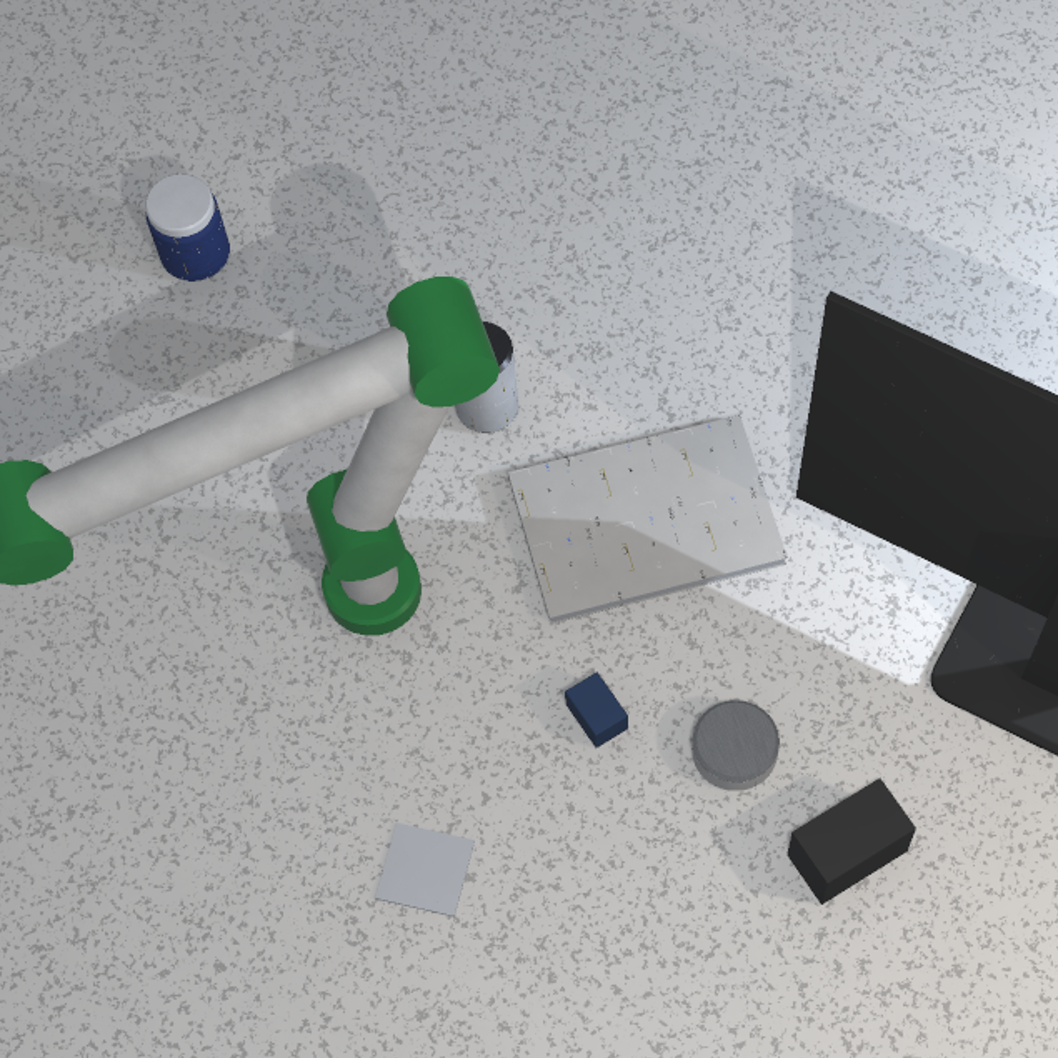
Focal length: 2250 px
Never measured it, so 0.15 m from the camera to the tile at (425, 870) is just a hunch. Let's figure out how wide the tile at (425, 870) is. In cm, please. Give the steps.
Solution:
Distance from the camera ≈ 218.1 cm
Edges: (386, 859), (464, 879)
Span in the image = √((464 - 386)² + (879 - 859)²) = 81 px
Actual span = distance from the camera × span in the image / focal length = 218.1 × 81 / 2250 = 7.9 cm
